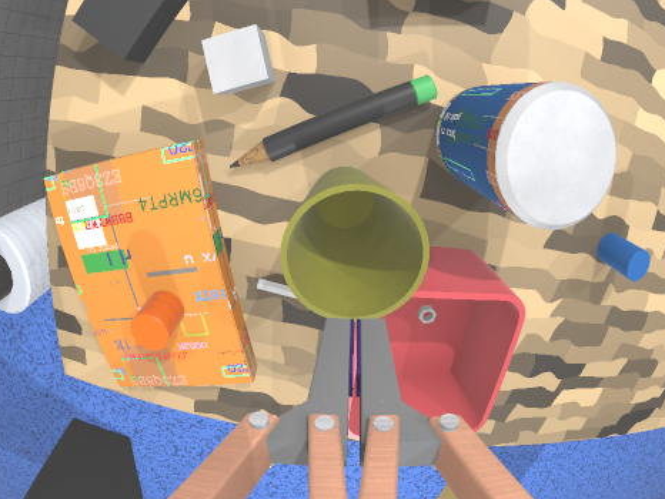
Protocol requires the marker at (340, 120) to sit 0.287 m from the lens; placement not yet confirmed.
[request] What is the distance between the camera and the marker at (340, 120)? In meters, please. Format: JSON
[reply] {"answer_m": 0.24}
